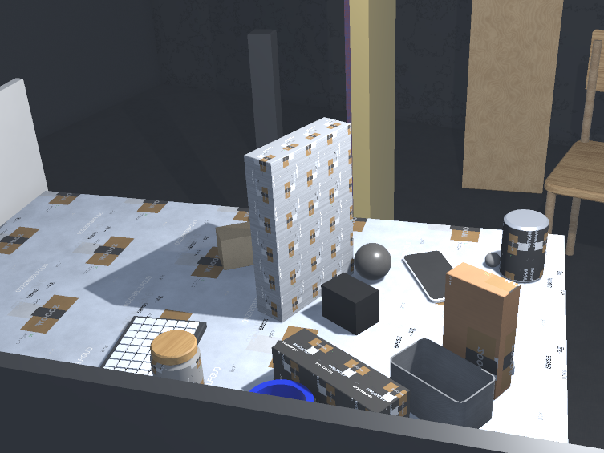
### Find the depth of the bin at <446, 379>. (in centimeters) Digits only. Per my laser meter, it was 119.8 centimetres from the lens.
119.8

